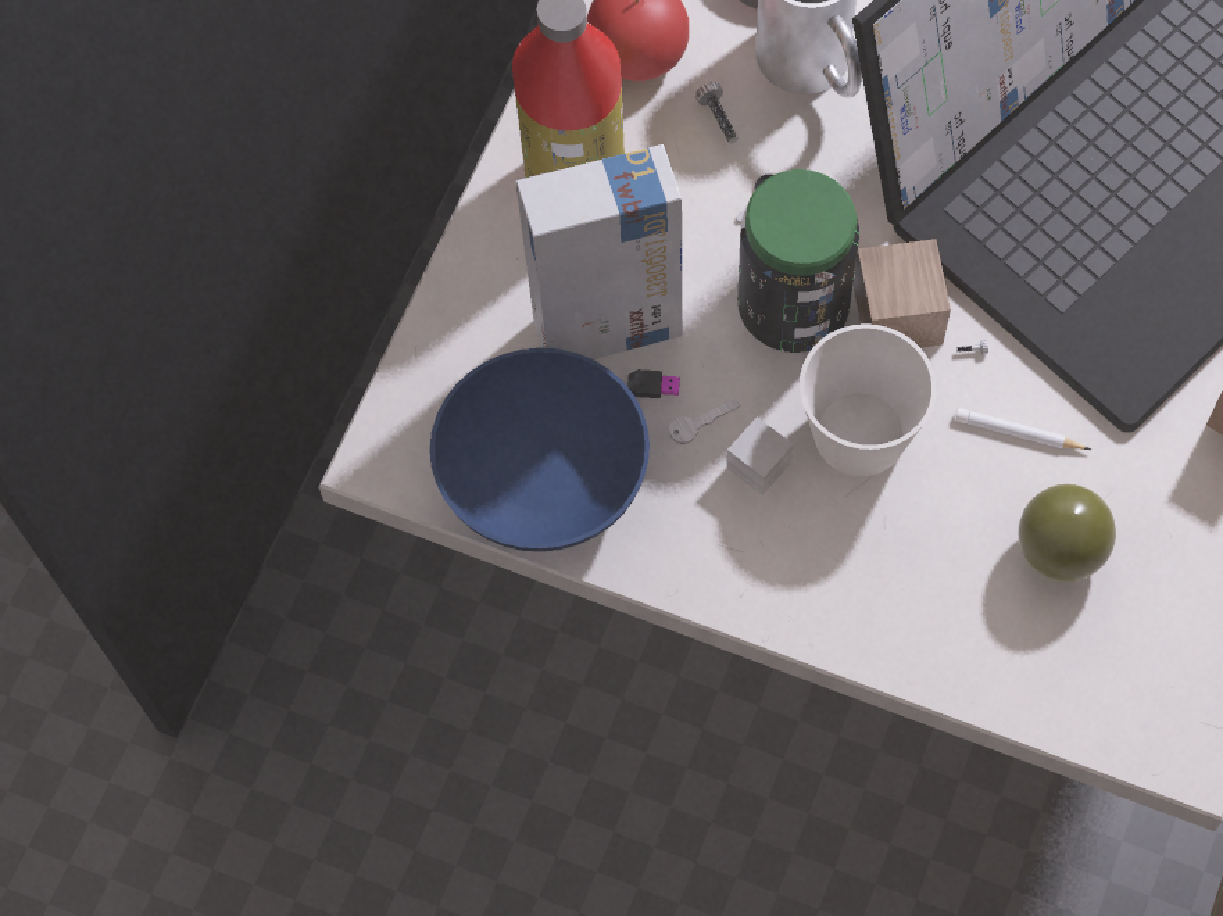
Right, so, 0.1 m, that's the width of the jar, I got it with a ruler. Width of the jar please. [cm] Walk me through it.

True size = 10.0 cm (from the question)
There's nothing to calculate: the width is 10.0 cm.
